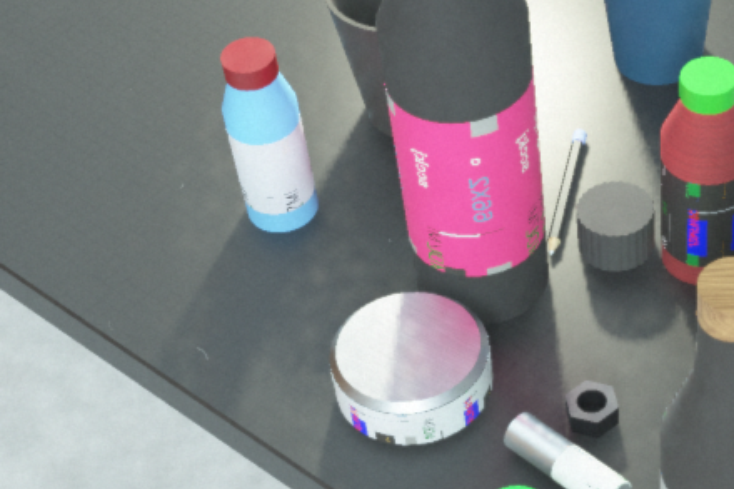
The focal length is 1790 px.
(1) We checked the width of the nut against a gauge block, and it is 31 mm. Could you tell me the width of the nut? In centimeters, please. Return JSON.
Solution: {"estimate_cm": 3.1}
